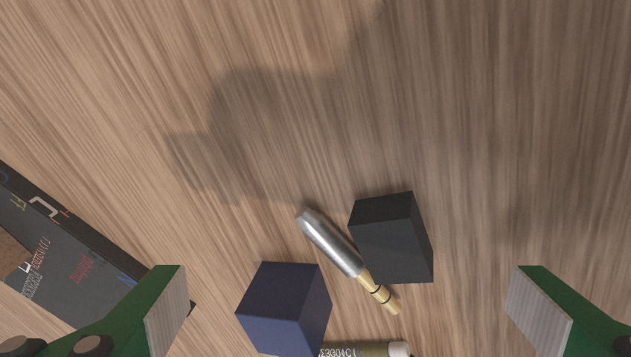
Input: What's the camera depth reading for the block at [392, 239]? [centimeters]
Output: 11.2
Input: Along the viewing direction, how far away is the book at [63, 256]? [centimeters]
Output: 20.7
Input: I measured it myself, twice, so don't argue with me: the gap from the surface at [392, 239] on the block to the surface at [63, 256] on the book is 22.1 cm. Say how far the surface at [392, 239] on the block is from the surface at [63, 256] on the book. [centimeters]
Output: 22.1
